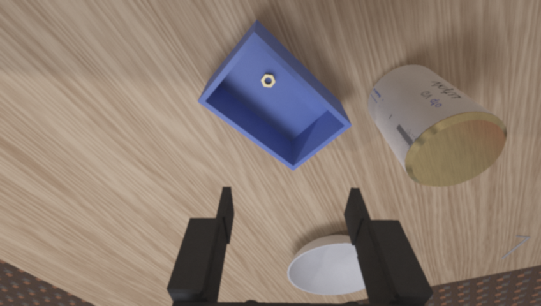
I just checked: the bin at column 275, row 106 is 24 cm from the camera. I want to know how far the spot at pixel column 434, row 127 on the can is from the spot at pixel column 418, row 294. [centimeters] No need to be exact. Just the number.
11
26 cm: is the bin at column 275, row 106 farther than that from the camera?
No.
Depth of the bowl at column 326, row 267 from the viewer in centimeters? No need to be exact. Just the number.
41
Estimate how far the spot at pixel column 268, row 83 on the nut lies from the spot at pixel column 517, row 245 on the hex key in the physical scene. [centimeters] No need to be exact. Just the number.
45
